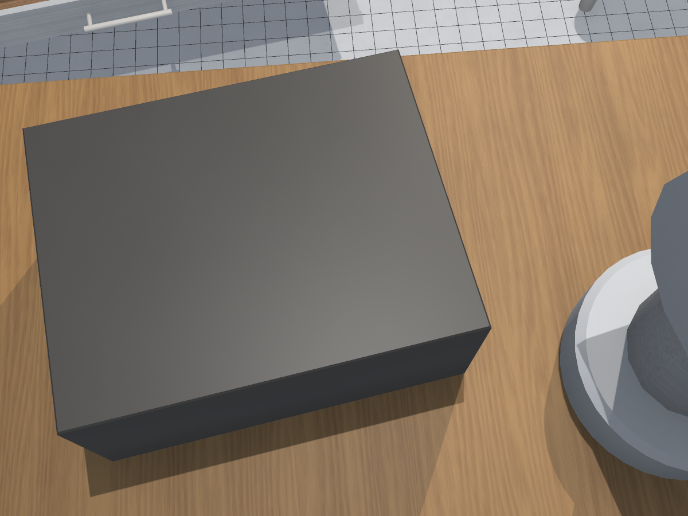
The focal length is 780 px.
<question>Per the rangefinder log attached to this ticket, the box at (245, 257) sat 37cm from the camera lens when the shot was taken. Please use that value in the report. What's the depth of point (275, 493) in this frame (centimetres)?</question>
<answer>41.7</answer>
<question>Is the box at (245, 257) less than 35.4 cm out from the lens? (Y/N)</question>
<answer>N.</answer>
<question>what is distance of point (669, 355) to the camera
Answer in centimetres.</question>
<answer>36</answer>
